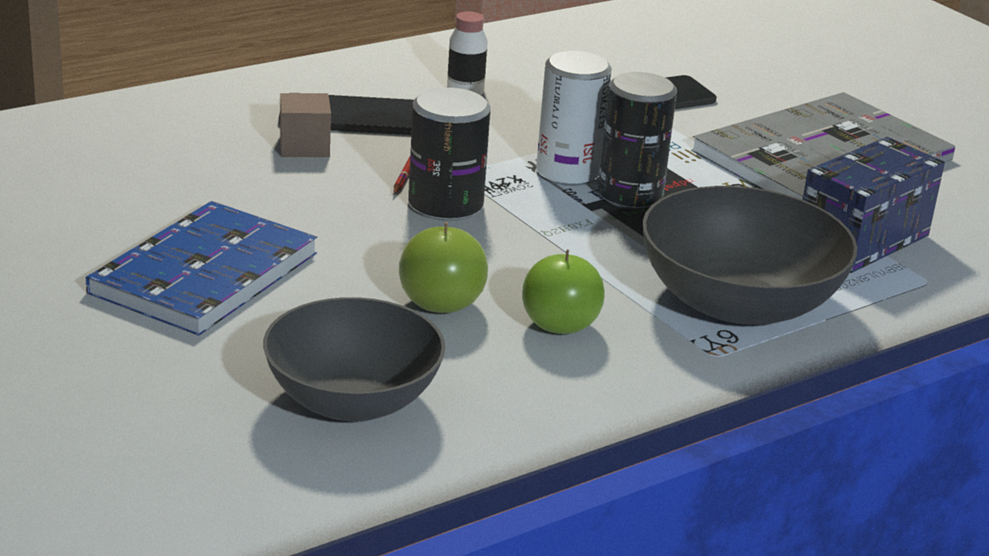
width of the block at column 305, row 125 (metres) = 0.05
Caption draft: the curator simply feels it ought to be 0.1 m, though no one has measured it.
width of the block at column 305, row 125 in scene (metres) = 0.05
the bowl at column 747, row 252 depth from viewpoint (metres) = 1.62
